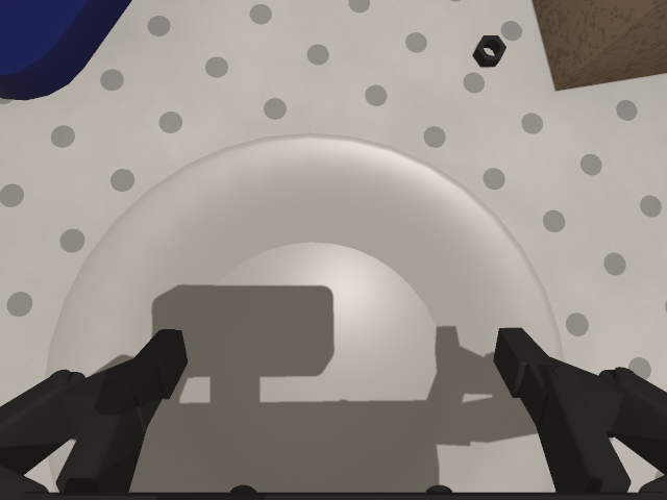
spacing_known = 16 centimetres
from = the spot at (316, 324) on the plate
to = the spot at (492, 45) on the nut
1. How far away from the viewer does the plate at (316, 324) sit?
18.2 centimetres.
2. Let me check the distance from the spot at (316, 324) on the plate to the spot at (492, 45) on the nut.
16 centimetres.
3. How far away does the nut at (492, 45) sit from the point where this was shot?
20.3 centimetres.
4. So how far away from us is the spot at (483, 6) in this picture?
20.9 centimetres.
